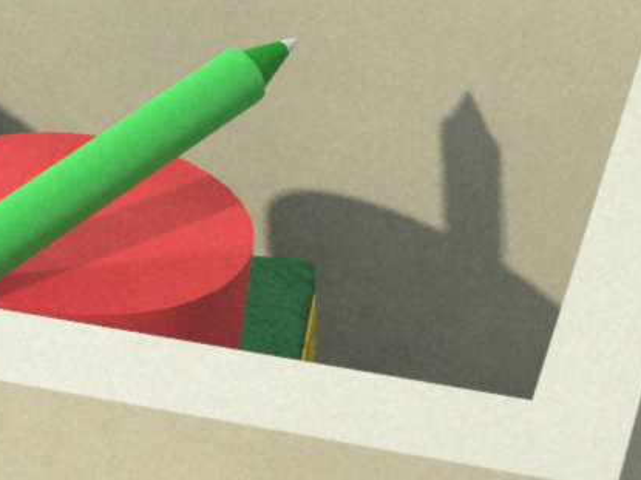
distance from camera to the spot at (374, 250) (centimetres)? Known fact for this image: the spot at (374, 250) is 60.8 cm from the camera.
60.8 cm
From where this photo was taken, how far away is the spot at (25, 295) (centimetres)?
46.9 cm
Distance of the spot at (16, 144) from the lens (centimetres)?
52.1 cm
